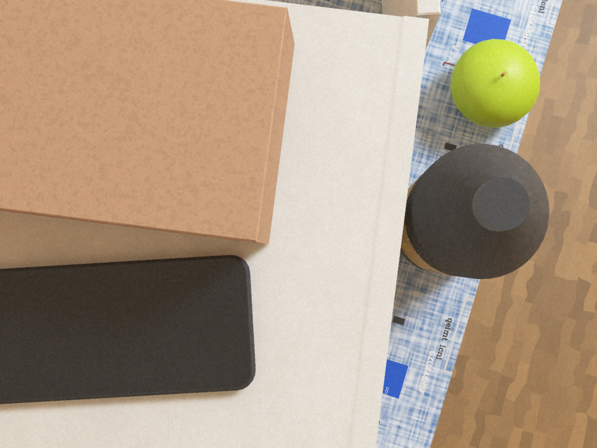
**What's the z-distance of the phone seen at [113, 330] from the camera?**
51.6 cm

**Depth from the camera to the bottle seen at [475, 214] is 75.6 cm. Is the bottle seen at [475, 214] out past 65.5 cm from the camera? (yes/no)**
yes

